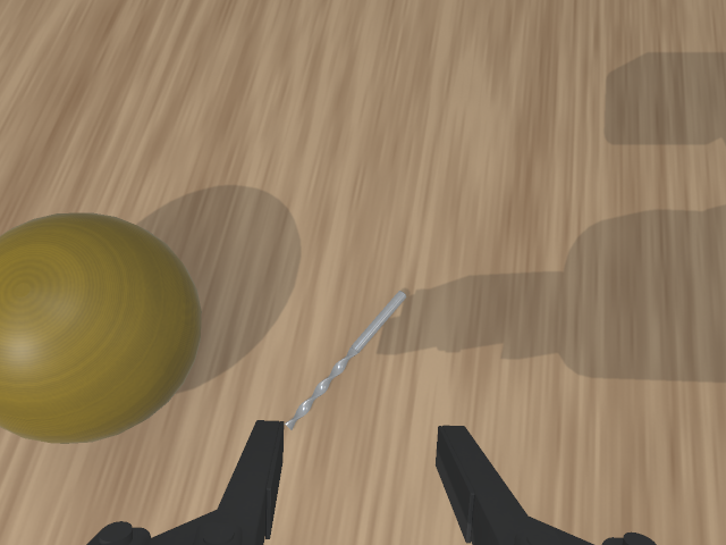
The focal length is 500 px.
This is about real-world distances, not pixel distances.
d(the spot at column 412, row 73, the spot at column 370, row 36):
2.8 cm
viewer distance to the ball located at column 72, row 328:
11.5 cm
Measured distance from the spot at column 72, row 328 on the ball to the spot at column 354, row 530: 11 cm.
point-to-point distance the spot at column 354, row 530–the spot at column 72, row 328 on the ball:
11 cm
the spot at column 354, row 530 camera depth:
16.7 cm
